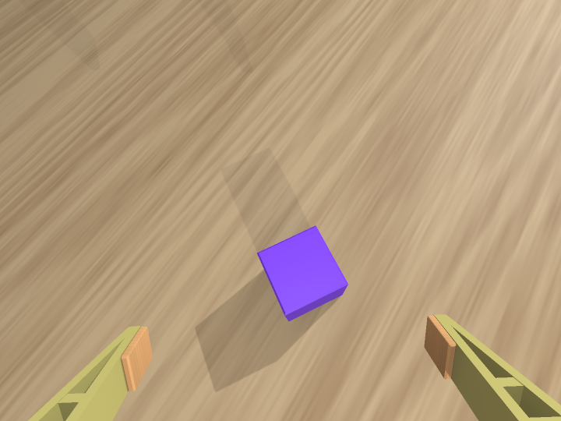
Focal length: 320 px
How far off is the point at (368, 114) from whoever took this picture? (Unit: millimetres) Approximately 275 millimeters.
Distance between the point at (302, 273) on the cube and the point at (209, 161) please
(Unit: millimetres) Approximately 137 millimeters.
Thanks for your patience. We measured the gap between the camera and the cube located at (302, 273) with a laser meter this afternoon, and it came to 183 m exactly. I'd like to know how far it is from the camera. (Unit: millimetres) 183 m can't be right. It looks like about 183 millimeters.
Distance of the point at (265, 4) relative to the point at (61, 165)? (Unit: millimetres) Approximately 267 millimeters.
